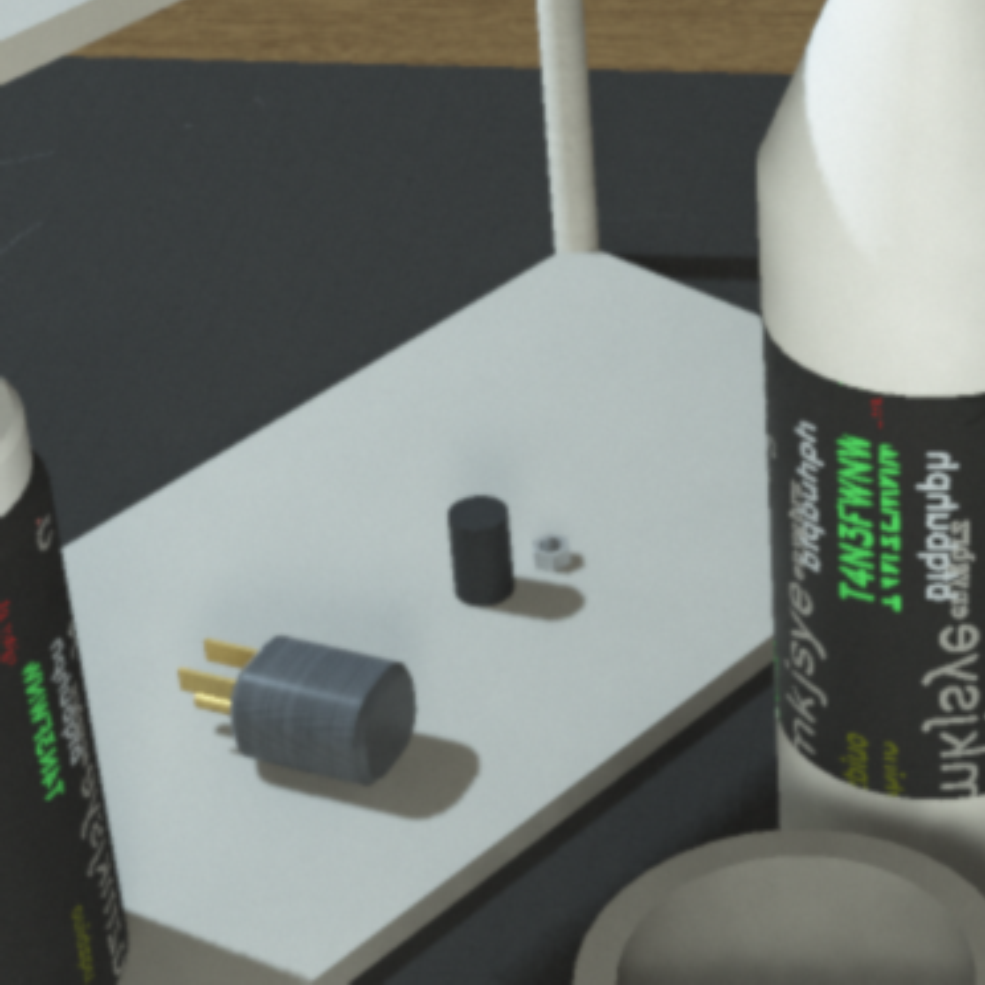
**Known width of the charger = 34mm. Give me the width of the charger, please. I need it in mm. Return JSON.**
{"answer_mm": 34}

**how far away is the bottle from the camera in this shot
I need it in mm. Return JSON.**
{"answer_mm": 794}

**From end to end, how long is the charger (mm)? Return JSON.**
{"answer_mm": 66}

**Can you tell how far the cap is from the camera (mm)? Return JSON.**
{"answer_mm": 987}

